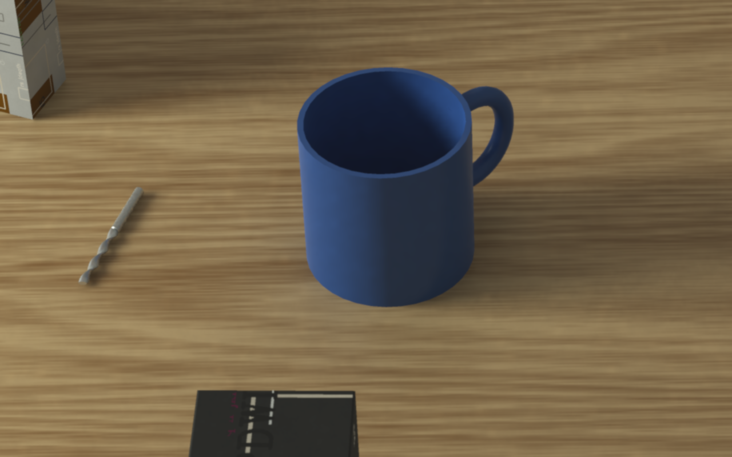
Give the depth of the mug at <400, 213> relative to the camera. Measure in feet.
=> 4.3
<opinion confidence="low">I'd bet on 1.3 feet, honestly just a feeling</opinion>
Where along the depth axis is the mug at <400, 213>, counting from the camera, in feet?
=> 4.3
